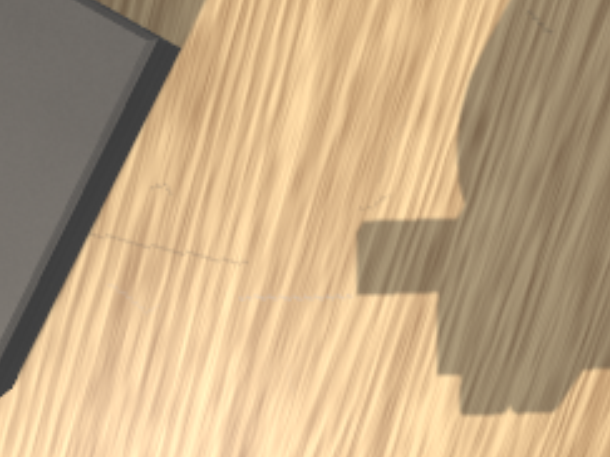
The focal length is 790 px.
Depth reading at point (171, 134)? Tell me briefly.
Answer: 16 cm from the camera.
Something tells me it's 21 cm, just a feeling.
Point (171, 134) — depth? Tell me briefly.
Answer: Close to 16 cm.
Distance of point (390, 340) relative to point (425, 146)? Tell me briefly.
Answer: Just about 4 cm.
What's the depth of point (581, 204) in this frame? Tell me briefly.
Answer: Approximately 16 cm.
